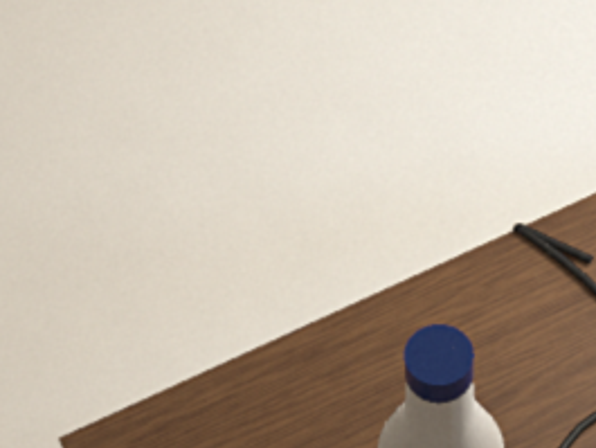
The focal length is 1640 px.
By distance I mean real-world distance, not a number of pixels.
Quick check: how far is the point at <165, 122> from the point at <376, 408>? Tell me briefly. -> Somewhere around 25.4 cm.
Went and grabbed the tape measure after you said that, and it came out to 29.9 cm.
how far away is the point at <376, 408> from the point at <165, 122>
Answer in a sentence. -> I get 29.9 cm.
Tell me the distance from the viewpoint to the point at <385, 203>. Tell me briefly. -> 120.8 cm from the camera.
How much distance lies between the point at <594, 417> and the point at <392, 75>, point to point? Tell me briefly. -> 33.1 cm
